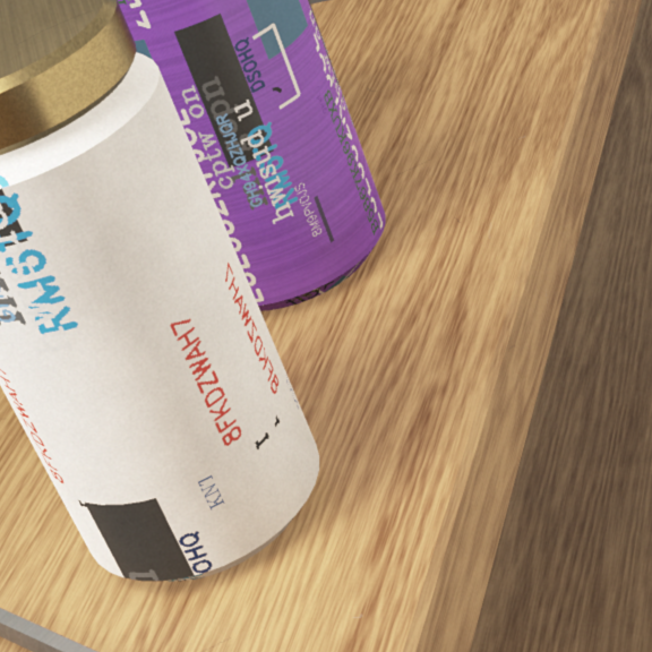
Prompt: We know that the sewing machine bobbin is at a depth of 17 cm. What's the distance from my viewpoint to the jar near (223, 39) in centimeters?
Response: approximately 43.6 cm

